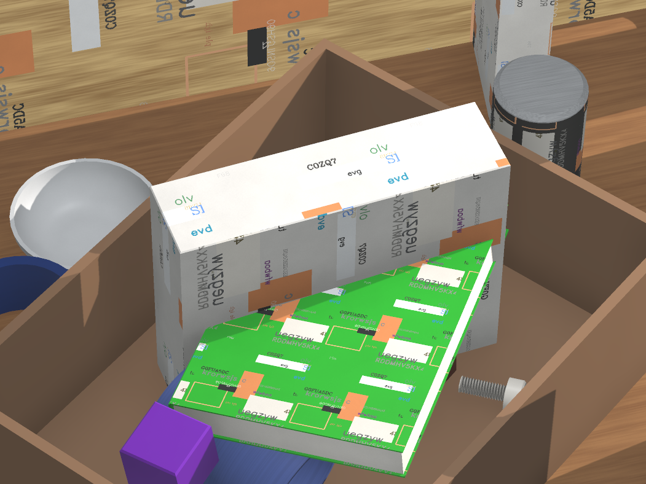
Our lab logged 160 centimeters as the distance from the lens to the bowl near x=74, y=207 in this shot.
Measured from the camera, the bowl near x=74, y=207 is 160 centimeters away.
